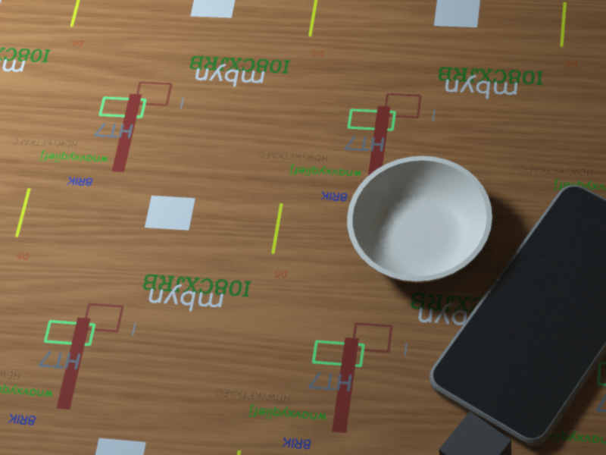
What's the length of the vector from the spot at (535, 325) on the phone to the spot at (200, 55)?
11.2 inches.
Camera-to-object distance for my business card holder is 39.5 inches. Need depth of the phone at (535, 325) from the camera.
34.2 inches.
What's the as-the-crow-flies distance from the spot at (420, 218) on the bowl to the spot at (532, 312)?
3.5 inches.
